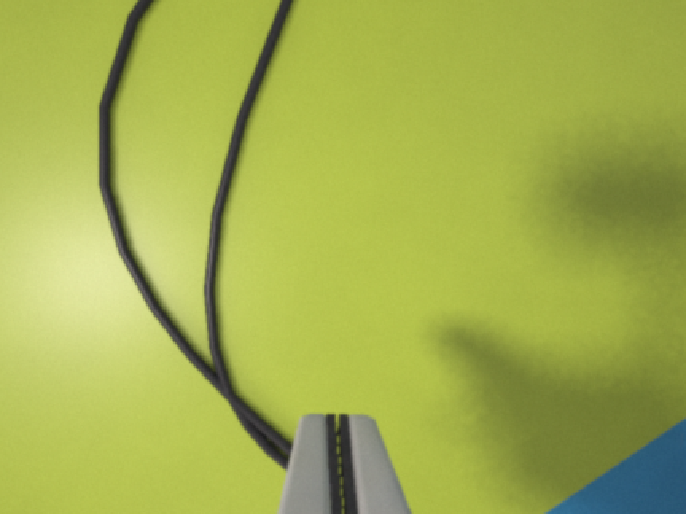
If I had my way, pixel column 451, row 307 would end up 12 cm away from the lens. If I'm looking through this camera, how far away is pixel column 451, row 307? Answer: 23.4 cm
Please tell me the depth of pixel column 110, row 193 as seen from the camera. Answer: 21.8 cm
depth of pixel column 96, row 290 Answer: 22.3 cm
